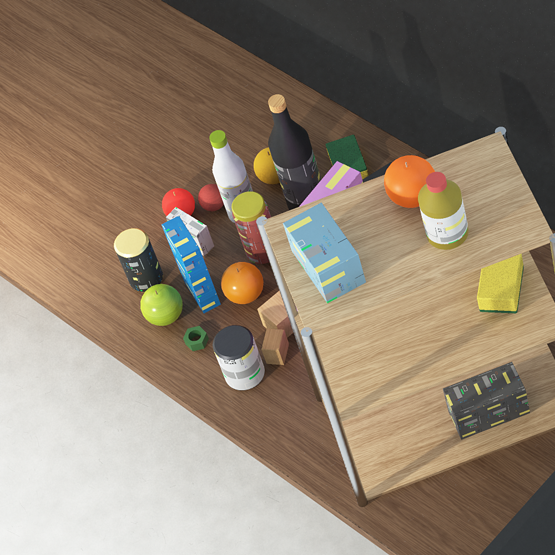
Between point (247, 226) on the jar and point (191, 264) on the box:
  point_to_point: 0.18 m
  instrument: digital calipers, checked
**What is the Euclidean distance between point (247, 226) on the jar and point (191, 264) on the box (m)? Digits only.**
0.18

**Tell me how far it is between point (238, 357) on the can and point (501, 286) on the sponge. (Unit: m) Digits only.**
0.7

